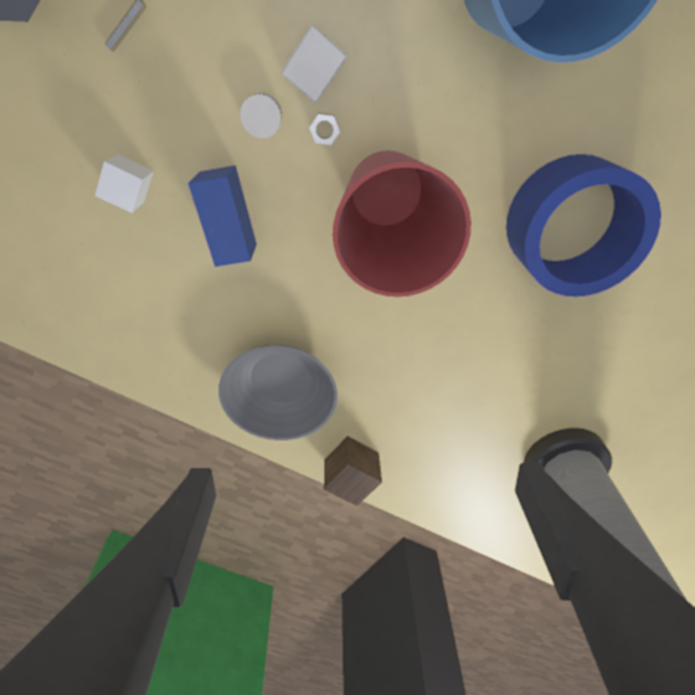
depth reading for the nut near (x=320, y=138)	363 mm
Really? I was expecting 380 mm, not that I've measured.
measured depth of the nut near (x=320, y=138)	363 mm
